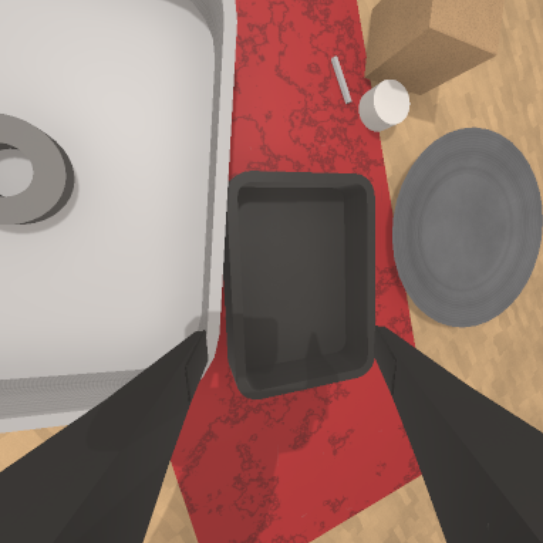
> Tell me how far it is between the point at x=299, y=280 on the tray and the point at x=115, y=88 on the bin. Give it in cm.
Roughly 19.9 centimeters
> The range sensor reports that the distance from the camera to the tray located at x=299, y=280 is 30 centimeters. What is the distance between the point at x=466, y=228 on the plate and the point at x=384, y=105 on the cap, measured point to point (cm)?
Roughly 16.7 centimeters
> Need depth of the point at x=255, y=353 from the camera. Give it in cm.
Roughly 29.9 centimeters
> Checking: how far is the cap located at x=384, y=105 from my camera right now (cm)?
Roughly 27.3 centimeters
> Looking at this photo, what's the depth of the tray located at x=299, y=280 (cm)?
30 centimeters
